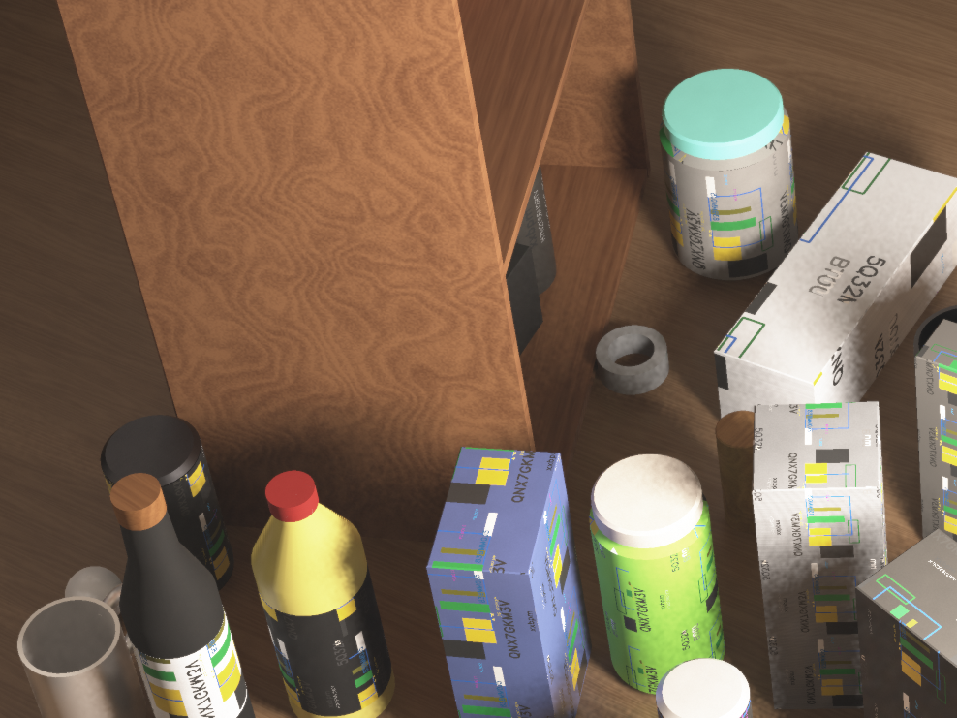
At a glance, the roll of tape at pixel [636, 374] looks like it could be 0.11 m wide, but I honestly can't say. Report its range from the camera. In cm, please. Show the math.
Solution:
Actual size ≈ 4.8 cm
Edges: (598, 364), (667, 355)
Size in pixels = √((667 − 598)² + (364 − 355)²) = 70 px
Focal length ≈ 2970 px
Distance = focal length × actual size ÷ size in pixels = 2970 × 4.8 ÷ 70 = 203.7 cm
